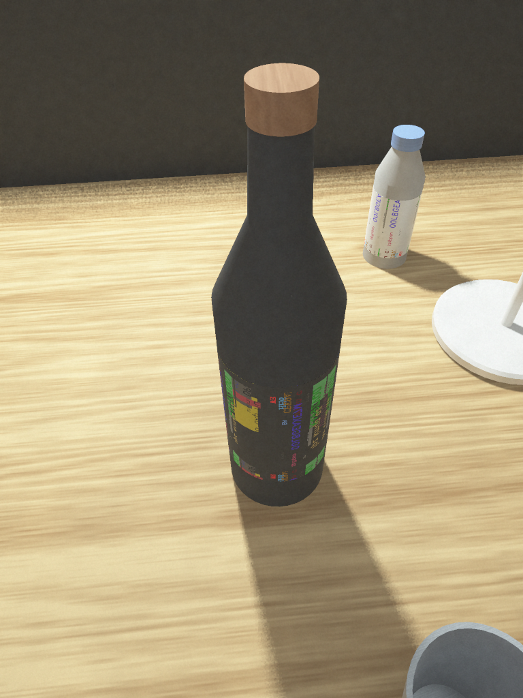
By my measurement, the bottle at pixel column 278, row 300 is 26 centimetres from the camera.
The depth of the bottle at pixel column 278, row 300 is 26 centimetres.
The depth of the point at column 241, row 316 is 27 centimetres.
